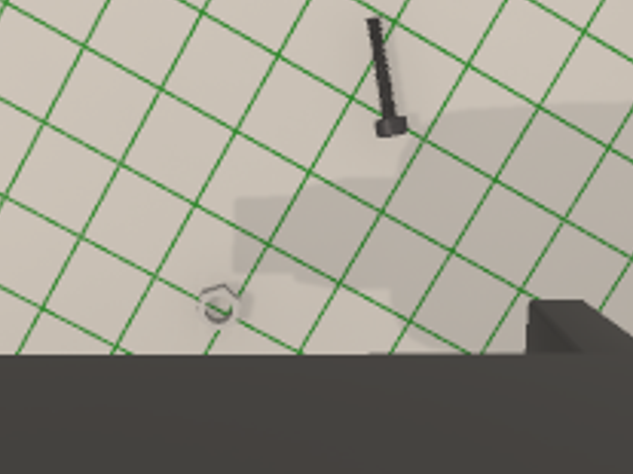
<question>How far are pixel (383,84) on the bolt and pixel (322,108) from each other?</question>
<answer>1.6 centimeters</answer>
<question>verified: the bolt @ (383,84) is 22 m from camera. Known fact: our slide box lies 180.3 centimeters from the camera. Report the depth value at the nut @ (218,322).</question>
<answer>23.2 centimeters</answer>
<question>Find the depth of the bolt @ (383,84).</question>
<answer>About 22.4 centimeters, going by the photo. Is 22 m a typo?</answer>
